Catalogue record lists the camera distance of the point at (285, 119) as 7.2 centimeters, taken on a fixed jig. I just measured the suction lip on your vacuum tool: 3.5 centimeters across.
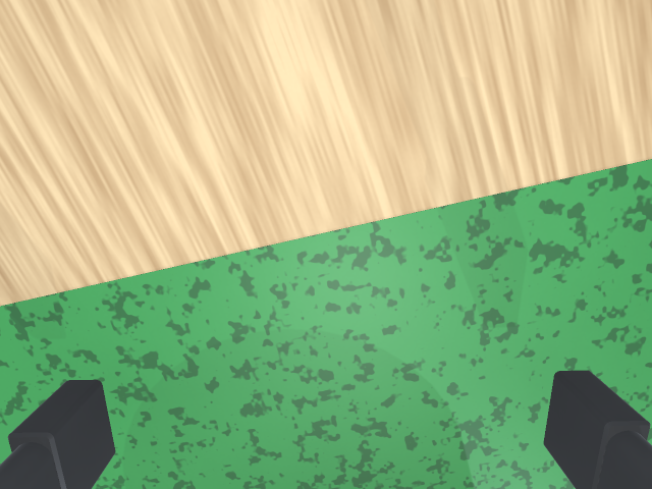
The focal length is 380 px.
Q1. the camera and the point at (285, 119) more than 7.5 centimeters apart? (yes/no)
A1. no

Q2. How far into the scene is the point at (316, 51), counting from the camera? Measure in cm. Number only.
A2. 6.9

